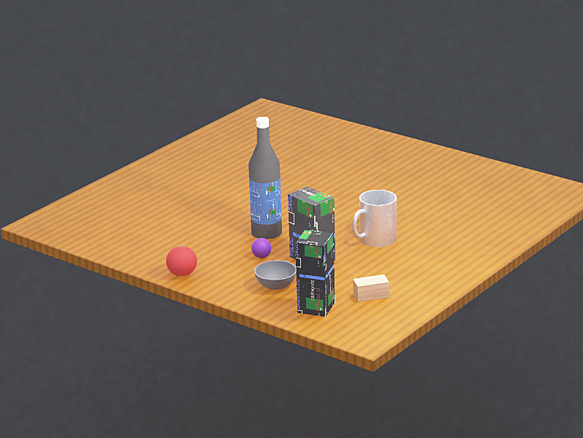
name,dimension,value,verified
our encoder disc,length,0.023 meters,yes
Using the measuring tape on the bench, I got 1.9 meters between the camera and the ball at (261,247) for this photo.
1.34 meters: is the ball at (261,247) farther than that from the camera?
yes
